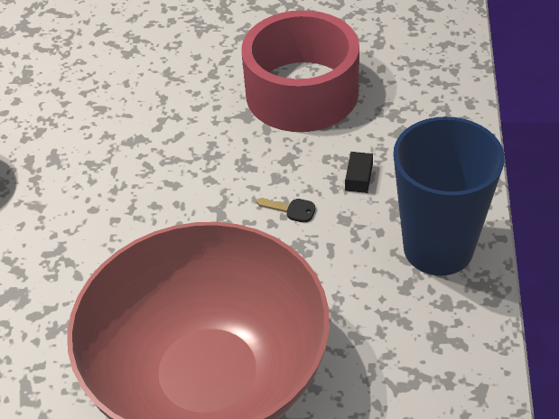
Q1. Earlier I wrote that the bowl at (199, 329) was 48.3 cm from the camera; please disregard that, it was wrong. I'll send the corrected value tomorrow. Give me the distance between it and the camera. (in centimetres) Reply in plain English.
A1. I'd say 67.1 cm.

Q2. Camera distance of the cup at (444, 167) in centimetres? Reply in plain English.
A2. Roughly 69 cm from the viewpoint.

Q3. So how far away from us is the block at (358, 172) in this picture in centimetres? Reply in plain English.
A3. Its depth is about 74.6 cm.

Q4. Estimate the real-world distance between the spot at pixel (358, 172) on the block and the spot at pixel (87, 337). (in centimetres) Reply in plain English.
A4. ~23.9 cm

